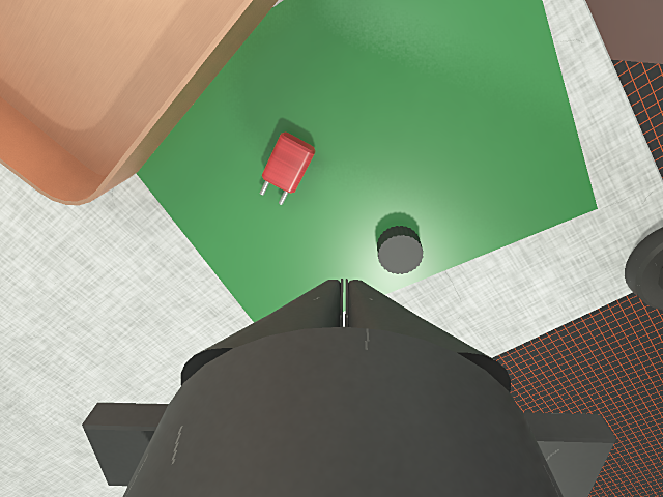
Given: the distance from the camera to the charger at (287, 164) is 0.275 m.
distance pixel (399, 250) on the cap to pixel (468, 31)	0.151 m
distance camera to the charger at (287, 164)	0.275 m
